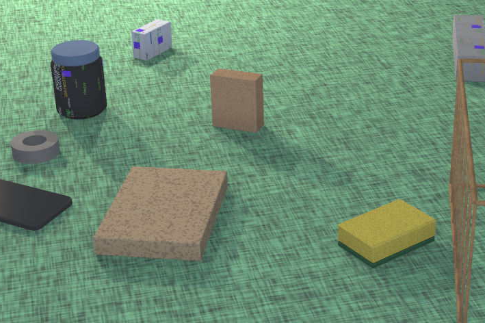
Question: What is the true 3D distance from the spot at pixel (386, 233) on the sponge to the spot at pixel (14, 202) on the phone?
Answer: 17.8 inches

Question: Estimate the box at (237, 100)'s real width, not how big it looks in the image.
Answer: 2.8 inches

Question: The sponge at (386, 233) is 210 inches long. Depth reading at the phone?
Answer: 48.2 inches

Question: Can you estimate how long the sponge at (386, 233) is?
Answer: It looks closer to 4 inches, so I'd double-check that 210 inches.

